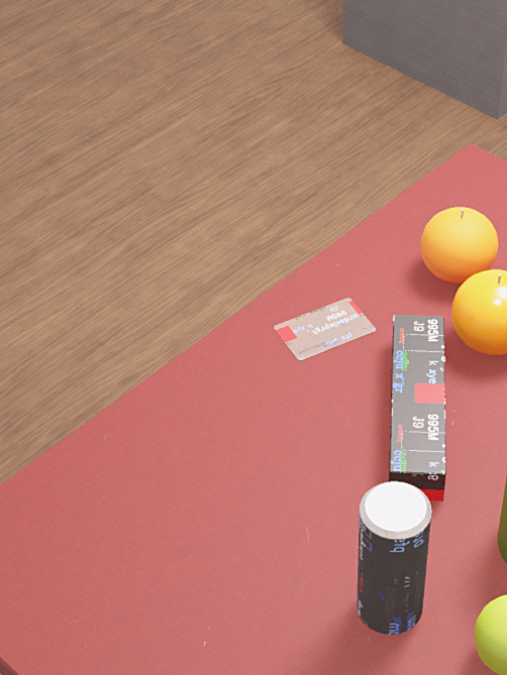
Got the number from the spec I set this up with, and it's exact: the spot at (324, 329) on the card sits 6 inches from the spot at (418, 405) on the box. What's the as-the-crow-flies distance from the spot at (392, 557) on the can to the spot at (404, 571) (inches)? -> 0.8
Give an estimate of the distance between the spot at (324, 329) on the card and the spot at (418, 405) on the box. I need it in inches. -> 6
